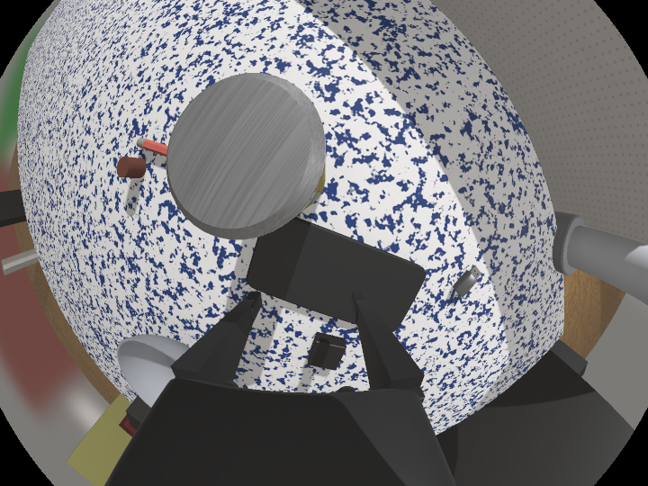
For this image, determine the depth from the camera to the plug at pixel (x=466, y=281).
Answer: approximately 20 centimeters
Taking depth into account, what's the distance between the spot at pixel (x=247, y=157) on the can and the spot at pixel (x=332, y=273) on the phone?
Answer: approximately 15 centimeters
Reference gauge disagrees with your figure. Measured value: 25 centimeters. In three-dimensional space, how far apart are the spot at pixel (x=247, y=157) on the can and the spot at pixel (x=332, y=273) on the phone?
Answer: 25 centimeters
